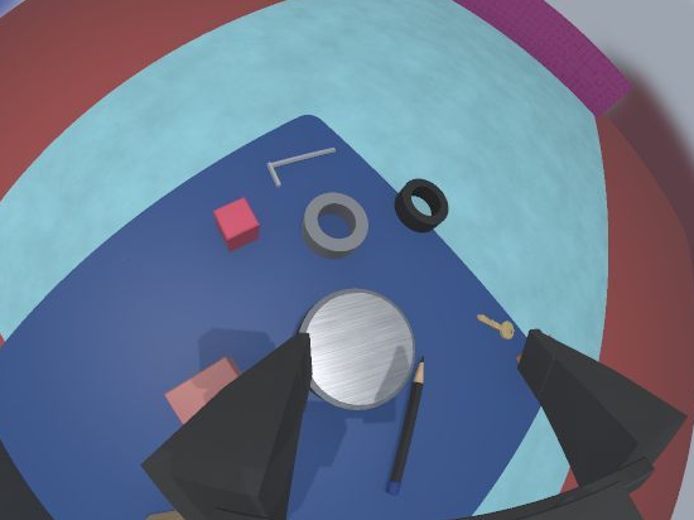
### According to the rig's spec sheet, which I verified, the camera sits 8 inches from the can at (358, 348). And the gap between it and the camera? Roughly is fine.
8 inches

